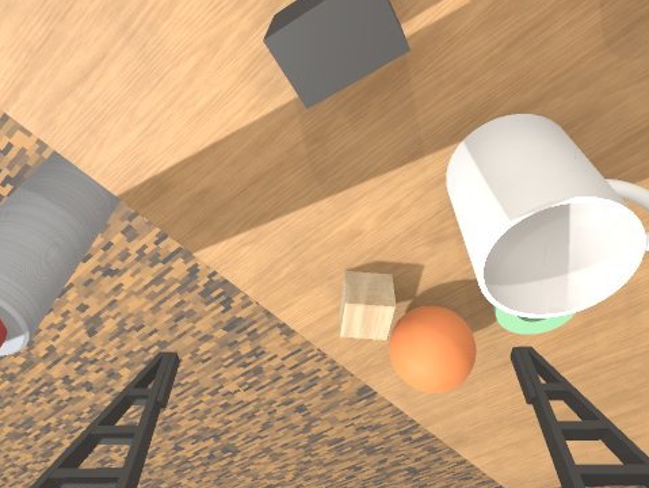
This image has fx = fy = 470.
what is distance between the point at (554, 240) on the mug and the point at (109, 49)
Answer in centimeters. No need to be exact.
A straight line from the point at (554, 240) on the mug to the point at (109, 49) would be 29 cm long.
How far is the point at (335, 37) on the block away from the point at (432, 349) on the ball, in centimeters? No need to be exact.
The distance from the point at (335, 37) on the block to the point at (432, 349) on the ball is 22 cm.
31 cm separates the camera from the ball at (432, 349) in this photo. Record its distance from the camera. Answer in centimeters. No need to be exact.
In camera coordinates, the ball at (432, 349) has a depth of 31 cm.
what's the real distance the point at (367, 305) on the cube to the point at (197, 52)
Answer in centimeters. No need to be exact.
The 3D distance between the point at (367, 305) on the cube and the point at (197, 52) comes to 18 cm.
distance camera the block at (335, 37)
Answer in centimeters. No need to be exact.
The camera is separated from the block at (335, 37) by 20 cm.
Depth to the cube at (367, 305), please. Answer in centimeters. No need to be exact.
Seen from the camera, the cube at (367, 305) lies at a depth of 31 cm.
